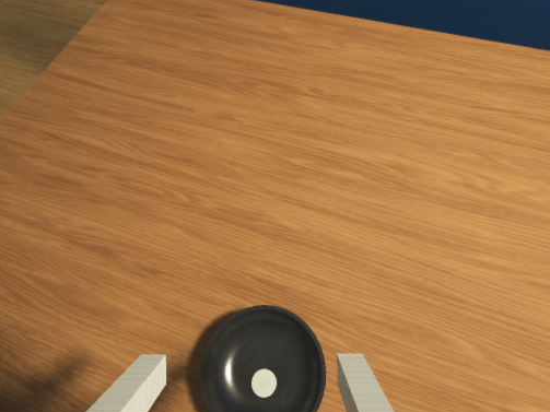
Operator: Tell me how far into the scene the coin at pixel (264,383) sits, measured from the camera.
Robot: About 239 millimeters
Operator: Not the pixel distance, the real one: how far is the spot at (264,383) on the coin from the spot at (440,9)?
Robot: About 524 millimeters
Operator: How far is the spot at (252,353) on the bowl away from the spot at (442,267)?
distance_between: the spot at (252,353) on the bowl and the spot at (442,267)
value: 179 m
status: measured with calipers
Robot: It looks closer to 179 millimeters, so I'd double-check that 179 m.
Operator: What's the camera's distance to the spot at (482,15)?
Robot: About 434 millimeters
